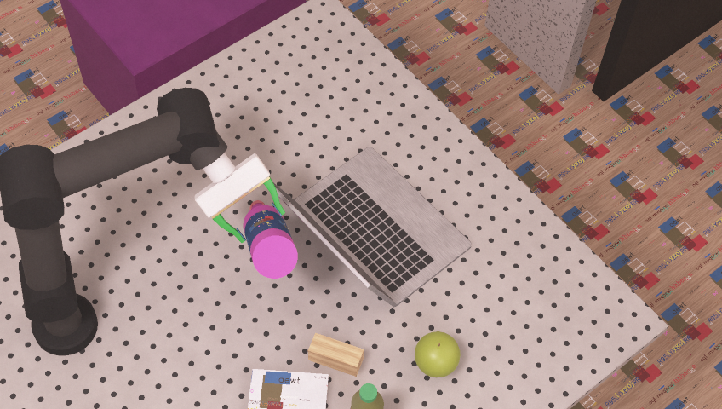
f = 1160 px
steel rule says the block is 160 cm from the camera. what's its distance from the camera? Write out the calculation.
Distance from the camera = 160.0 cm (your figure)
Answer: 160.0 cm
